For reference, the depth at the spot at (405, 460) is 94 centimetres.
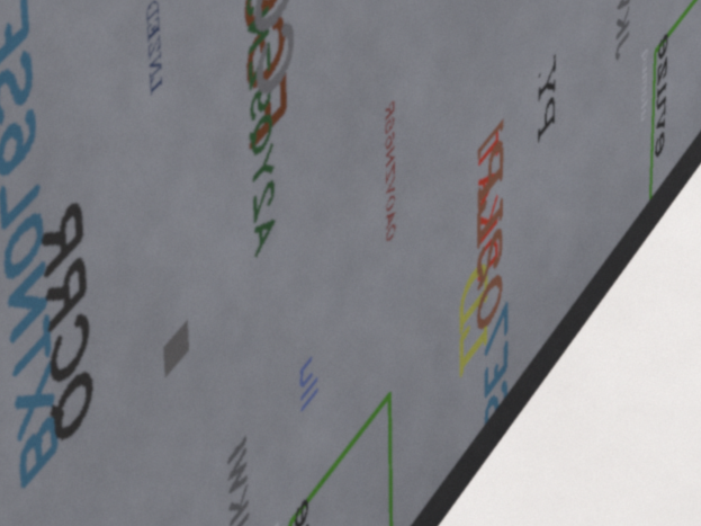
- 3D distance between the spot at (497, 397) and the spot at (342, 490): 9.4 centimetres
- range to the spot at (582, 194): 101.4 centimetres
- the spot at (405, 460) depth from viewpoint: 94 centimetres
